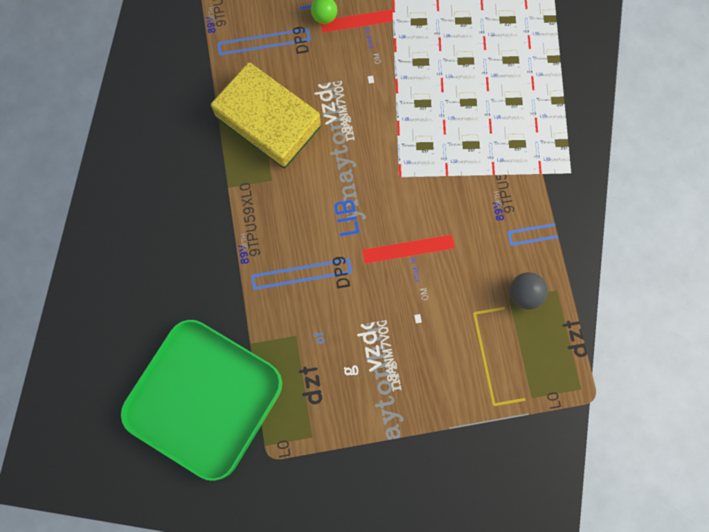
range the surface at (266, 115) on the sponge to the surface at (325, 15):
15.6 cm
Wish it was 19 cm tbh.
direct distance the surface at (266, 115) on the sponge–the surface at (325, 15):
15.6 cm
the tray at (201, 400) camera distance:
84.3 cm
